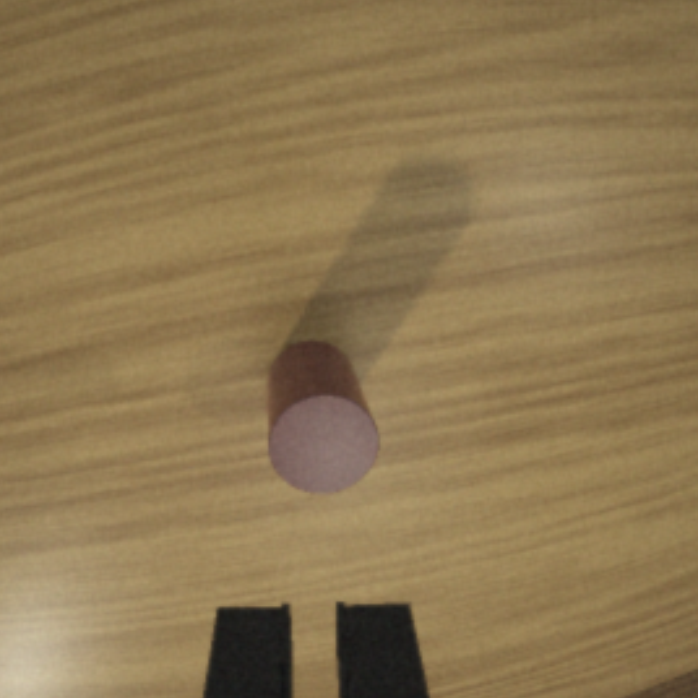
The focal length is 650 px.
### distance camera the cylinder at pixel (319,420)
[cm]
18.3

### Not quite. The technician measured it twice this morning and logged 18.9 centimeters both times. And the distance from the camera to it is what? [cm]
18.9

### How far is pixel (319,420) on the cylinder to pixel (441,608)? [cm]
15

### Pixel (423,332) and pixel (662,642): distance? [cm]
24.5

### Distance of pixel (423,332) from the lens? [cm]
24.4

